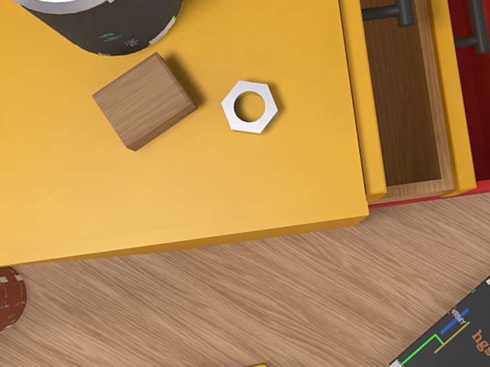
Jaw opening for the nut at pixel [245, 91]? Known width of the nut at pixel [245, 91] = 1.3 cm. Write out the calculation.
Real span = 1.3 cm (from the question)
There's nothing to calculate: the width is 1.3 cm.
